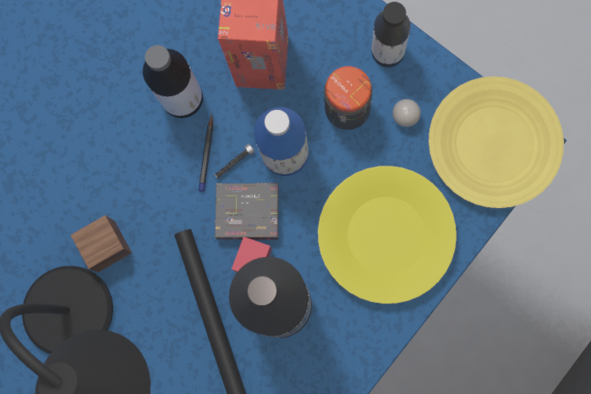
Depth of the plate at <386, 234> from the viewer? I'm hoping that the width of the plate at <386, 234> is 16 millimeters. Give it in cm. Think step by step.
Actual span ≈ 19.1 cm
Endpoints: (338, 186), (436, 284)
Apparent span = sqrt((436 - 338)^2 + (284 - 186)^2) = 139 px
Focal length ≈ 910 px
Depth = focal length * actual span / apparent span = 910 * 19.1 / 139 = 125.0 cm
